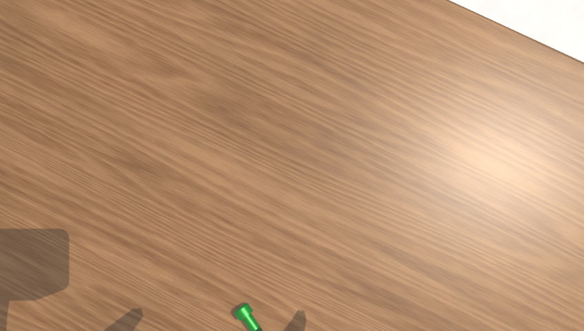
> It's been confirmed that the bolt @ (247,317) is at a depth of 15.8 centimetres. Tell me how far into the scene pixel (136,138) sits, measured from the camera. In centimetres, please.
The depth is 16.8 centimetres.
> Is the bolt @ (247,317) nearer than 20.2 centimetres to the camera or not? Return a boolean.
true
